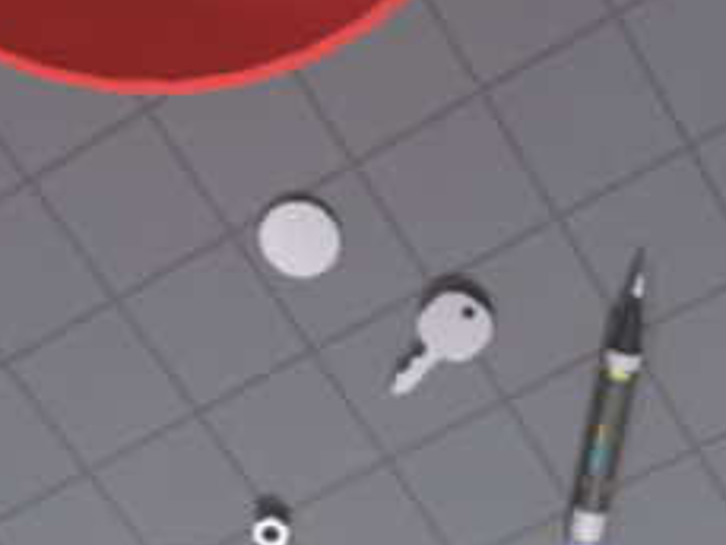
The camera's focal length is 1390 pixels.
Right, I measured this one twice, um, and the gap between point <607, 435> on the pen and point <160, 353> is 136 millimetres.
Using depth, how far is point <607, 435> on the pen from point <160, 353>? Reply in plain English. 136 millimetres, as you mentioned.
